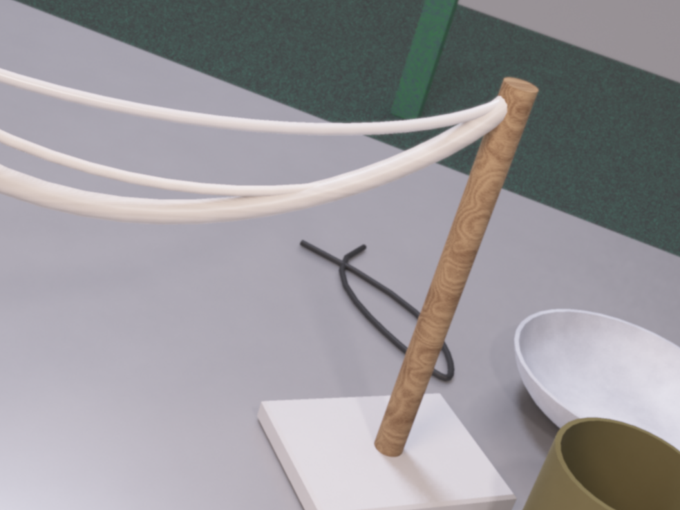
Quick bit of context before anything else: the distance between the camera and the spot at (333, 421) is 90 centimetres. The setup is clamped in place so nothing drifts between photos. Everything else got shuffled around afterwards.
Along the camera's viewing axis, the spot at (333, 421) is 90 centimetres out.
